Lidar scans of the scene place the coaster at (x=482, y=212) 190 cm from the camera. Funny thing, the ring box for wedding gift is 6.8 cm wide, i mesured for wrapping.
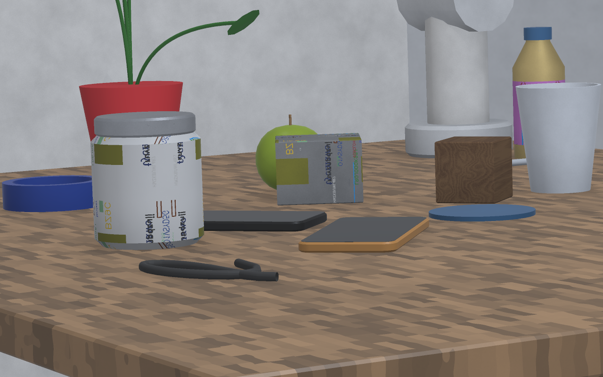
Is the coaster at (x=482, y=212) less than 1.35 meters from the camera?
No
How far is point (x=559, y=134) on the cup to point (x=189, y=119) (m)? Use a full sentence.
The straight-line distance between point (x=559, y=134) on the cup and point (x=189, y=119) is 0.42 meters.
